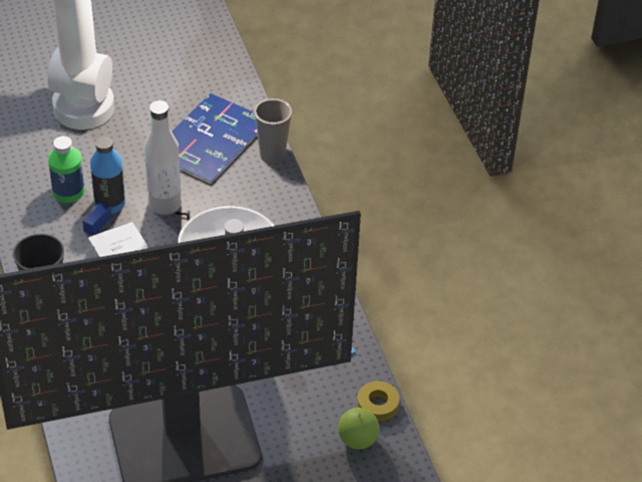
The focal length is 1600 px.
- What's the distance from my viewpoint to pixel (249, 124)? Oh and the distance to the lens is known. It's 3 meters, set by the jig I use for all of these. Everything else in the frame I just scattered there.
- 3 meters
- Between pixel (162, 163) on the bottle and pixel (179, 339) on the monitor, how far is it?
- 0.51 meters
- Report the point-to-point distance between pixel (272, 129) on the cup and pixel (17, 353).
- 0.79 meters
